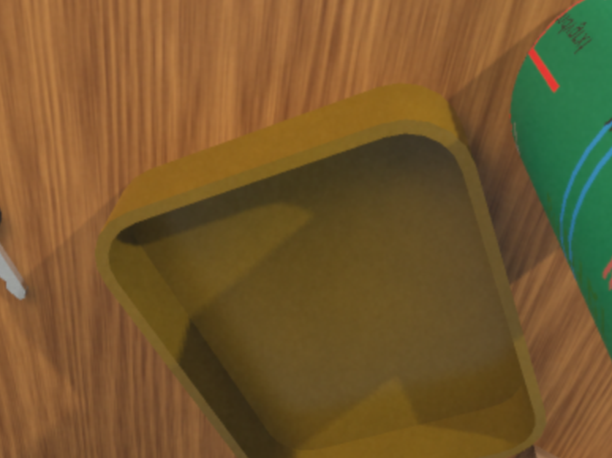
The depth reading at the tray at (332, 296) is 24 cm.
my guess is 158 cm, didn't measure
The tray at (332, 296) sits 24 cm from the camera.
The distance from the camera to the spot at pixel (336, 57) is 20 cm.
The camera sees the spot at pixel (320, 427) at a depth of 28 cm.
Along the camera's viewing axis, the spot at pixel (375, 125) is 18 cm out.
